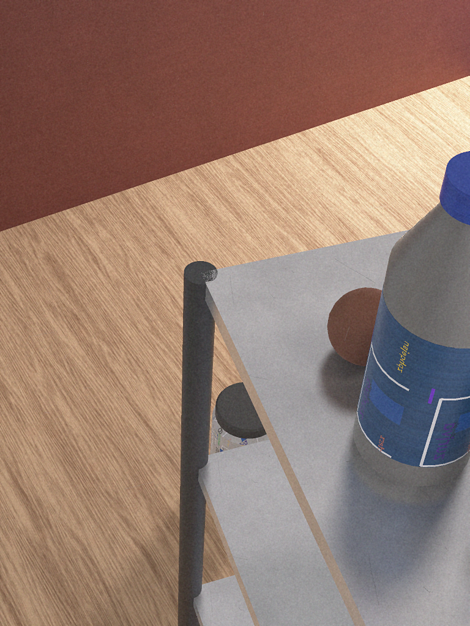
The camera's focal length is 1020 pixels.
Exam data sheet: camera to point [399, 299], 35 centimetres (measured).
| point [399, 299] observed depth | 35 centimetres |
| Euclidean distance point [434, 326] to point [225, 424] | 55 centimetres |
